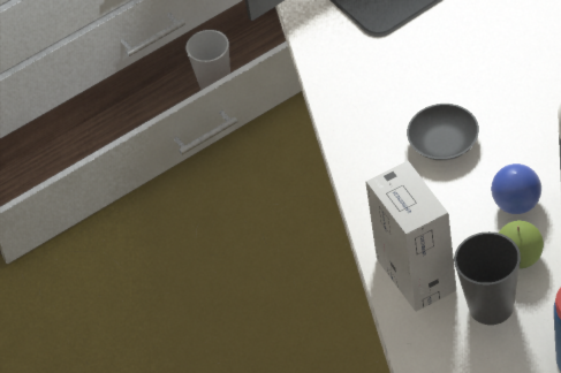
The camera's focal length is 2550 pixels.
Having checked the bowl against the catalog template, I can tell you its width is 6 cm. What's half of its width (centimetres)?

3 cm.

